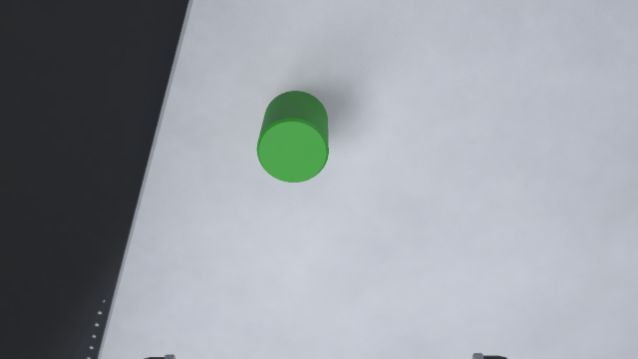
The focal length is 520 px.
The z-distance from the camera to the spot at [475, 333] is 31.8 centimetres.
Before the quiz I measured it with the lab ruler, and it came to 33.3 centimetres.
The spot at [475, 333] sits 33.3 centimetres from the camera.
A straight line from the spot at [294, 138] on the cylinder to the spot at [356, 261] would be 10.8 centimetres long.
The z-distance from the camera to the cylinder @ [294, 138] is 22.6 centimetres.
